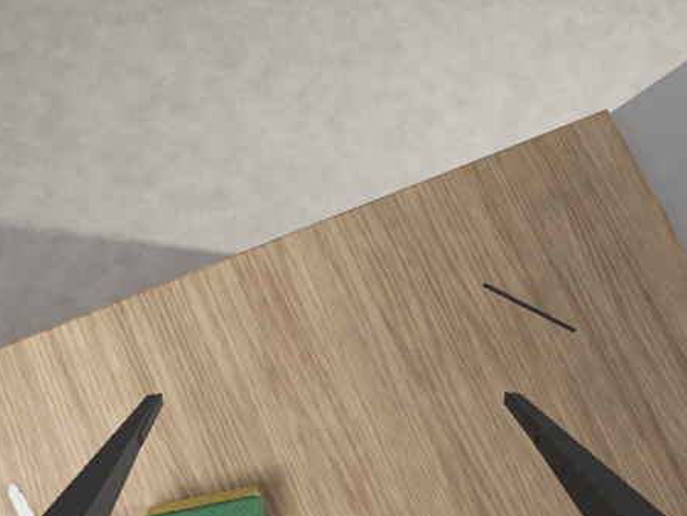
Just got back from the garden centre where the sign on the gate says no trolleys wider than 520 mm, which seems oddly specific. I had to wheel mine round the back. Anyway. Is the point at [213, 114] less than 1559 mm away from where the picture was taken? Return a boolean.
true
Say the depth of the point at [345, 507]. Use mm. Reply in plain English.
Its depth is about 326 mm.
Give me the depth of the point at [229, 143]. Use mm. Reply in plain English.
Depth: 1249 mm.
